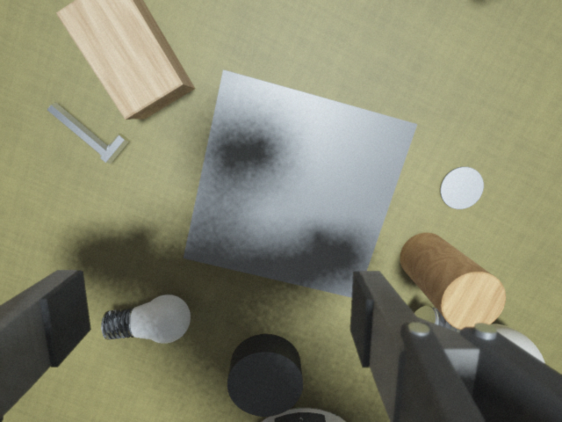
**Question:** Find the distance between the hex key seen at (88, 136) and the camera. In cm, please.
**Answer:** 19.7 cm

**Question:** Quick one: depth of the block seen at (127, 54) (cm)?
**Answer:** 16.5 cm

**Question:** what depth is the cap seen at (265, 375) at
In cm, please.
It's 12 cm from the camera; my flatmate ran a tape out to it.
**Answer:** 12 cm

